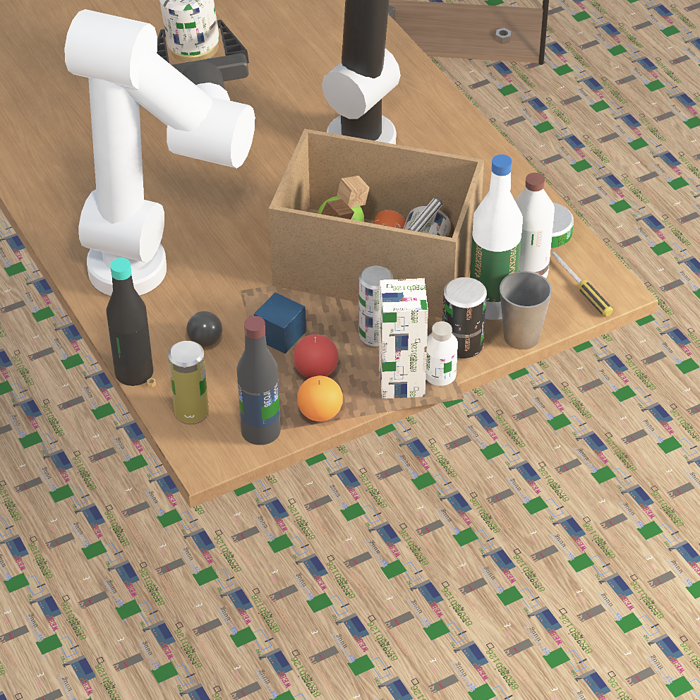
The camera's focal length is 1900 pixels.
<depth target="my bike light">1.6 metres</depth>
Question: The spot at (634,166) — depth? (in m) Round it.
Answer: around 4.7 metres

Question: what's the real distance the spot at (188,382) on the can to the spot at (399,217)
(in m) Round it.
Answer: around 0.5 metres

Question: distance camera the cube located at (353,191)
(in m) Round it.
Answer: around 3 metres

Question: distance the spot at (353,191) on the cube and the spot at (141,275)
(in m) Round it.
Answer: around 0.4 metres

